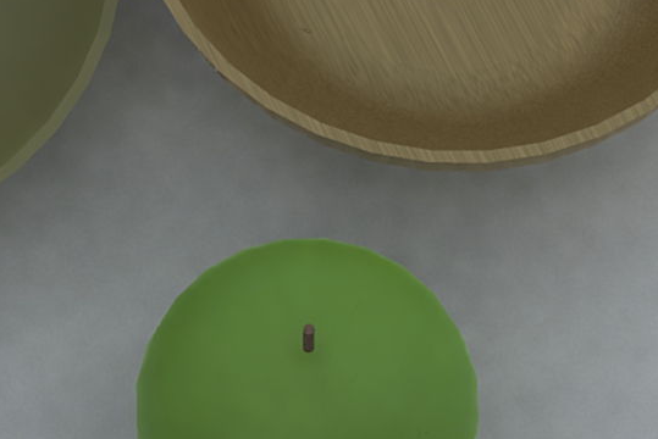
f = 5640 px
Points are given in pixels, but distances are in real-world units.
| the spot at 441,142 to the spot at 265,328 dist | 0.1 m |
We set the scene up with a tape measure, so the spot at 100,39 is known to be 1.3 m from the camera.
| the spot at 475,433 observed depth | 1.3 m |
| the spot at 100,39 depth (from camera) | 1.3 m |
